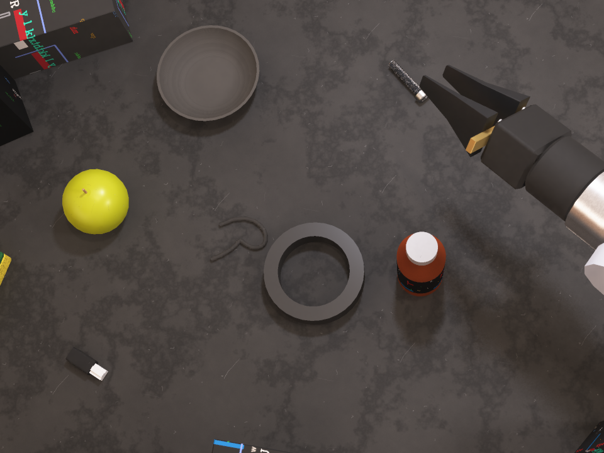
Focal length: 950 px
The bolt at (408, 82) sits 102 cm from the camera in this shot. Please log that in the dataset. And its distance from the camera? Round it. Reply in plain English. That's given as 102 cm.
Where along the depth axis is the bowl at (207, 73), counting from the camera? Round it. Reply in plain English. It's 106 cm away.
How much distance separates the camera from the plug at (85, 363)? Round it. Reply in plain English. Depth: 97 cm.
